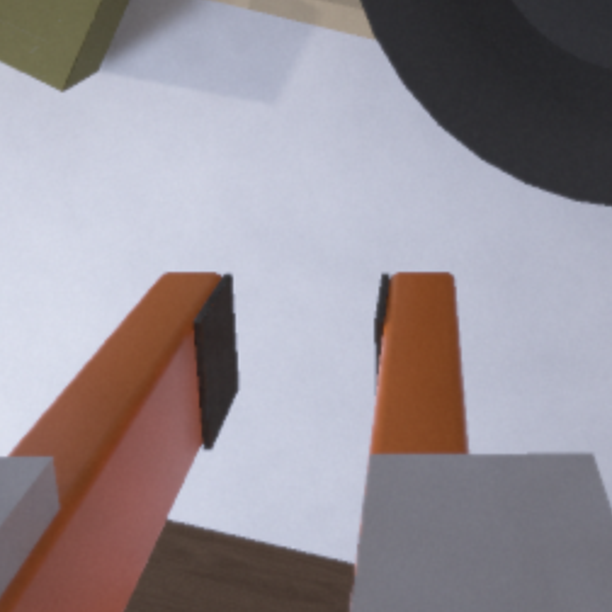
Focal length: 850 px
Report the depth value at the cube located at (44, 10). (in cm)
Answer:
32 cm
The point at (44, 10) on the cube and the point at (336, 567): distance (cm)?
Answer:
133.1 cm
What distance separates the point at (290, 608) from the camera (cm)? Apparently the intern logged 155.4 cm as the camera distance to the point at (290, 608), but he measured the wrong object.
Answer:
157.3 cm
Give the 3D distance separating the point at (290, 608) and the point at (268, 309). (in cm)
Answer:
126.8 cm
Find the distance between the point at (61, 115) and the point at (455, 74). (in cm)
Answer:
16.9 cm
